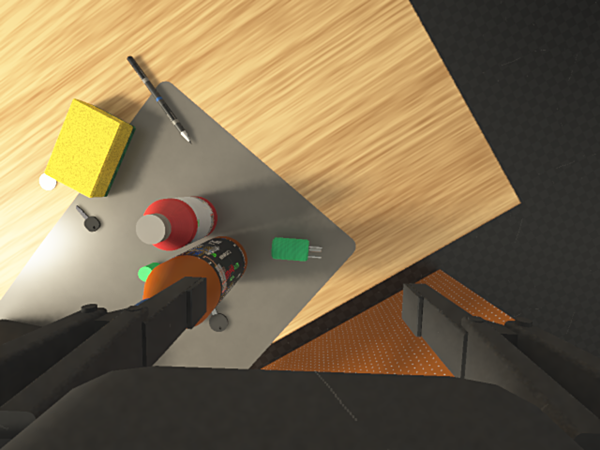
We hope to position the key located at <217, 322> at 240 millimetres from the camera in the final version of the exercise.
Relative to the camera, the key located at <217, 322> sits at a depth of 446 millimetres.
